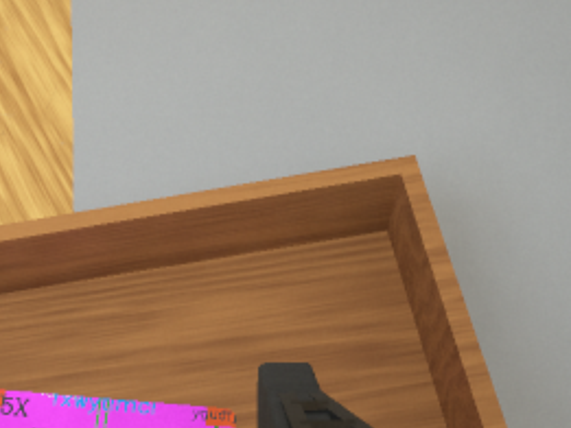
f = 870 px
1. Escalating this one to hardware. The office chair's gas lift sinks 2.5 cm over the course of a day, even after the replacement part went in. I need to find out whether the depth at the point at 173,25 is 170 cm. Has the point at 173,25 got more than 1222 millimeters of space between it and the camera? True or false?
false
